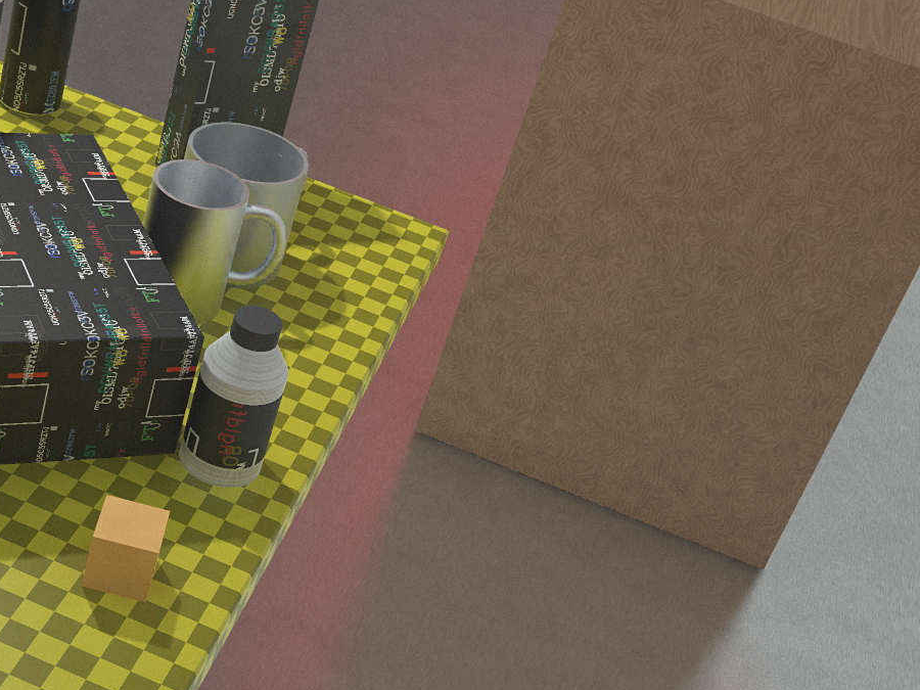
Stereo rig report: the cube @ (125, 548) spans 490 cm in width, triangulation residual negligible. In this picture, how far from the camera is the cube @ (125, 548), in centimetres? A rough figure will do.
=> 91 cm
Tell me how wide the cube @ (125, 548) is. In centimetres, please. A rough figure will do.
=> That 490 cm doesn't fit this picture. I'd estimate 4 cm.
